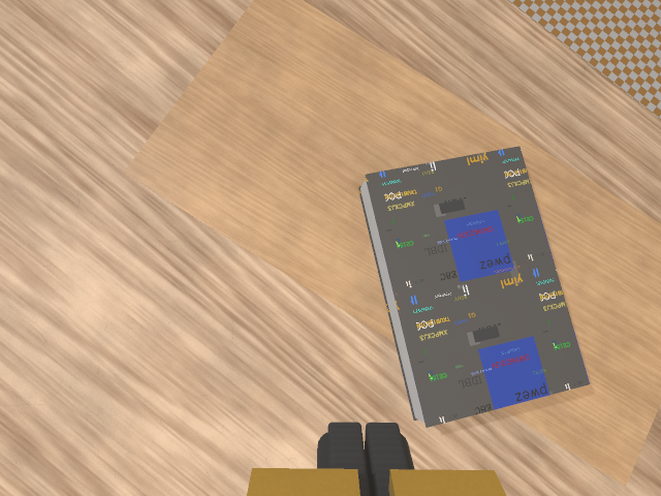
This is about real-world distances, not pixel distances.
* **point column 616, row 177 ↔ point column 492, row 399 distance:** 243 millimetres
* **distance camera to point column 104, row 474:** 371 millimetres
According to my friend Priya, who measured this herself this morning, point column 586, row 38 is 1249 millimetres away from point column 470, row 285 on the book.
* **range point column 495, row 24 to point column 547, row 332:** 291 millimetres
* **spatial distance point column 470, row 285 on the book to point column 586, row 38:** 1249 millimetres
